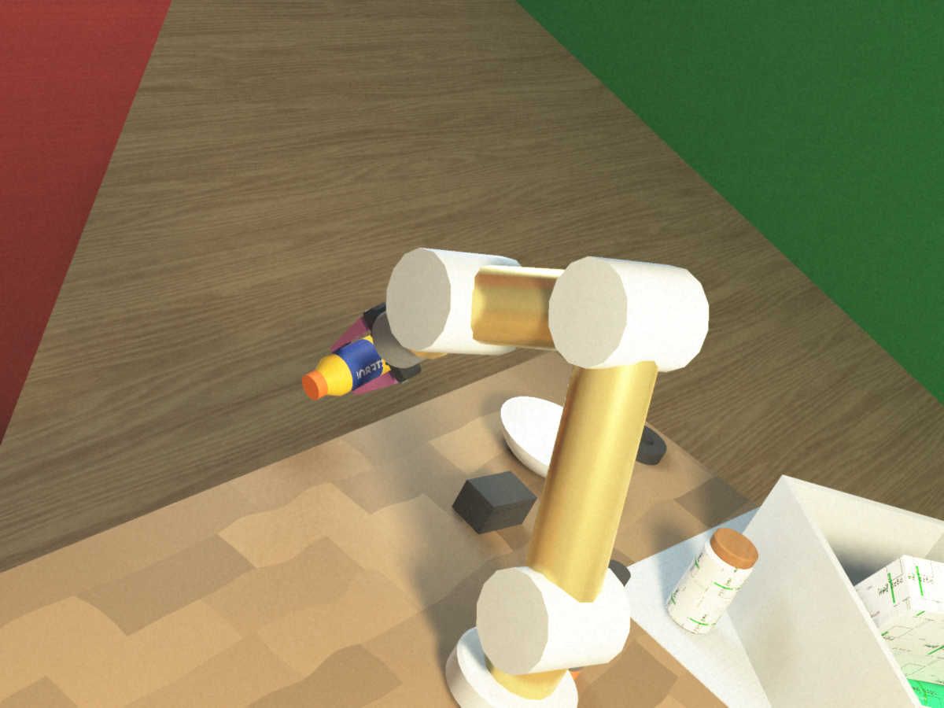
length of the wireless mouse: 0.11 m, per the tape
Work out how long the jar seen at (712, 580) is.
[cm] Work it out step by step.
Distance from the camera ≈ 179.5 cm
Edge pixels: (681, 627), (742, 535)
Size in pixels = √((742 − 681)² + (627 − 535)²) = 110 px
Focal length ≈ 1570 px
Physical size = distance from the camera × size in pixels / focal length = 179.5 × 110 / 1570 = 12.6 cm
